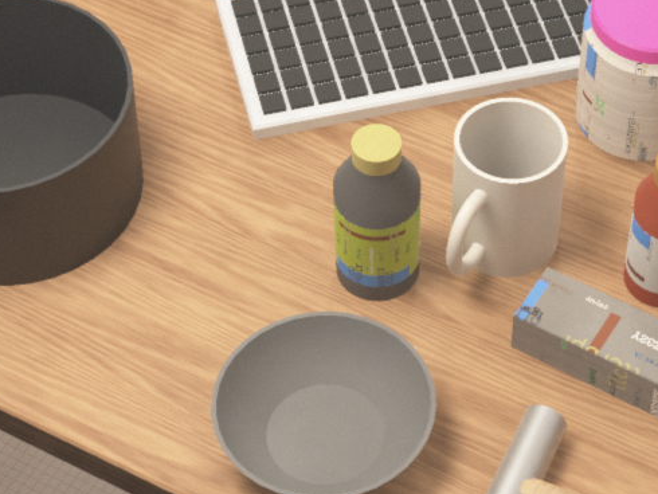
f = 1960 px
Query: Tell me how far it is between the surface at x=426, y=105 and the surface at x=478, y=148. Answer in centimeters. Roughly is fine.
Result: 10 centimetres
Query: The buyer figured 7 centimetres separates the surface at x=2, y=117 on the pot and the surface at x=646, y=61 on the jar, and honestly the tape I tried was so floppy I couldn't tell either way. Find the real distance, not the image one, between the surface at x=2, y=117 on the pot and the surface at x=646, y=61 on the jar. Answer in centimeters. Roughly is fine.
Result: 44 centimetres
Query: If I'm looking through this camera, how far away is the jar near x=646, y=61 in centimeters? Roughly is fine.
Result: 124 centimetres
